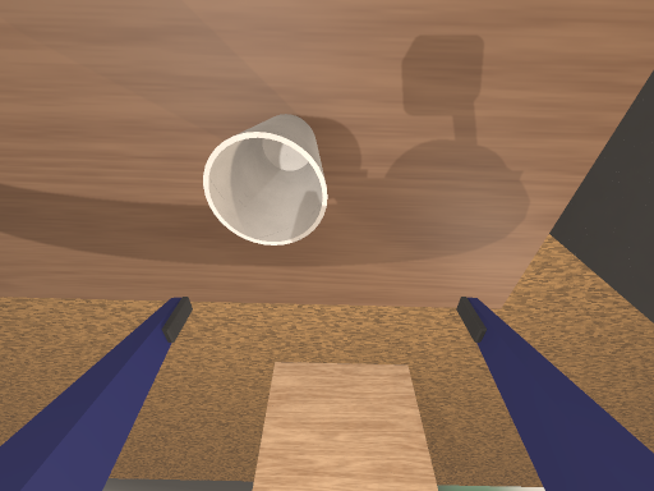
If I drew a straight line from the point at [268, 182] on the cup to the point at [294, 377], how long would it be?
1.627 meters
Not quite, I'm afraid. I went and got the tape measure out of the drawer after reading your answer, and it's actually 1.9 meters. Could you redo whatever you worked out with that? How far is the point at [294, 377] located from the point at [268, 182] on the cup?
1.9 meters
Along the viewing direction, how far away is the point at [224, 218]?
0.201 meters
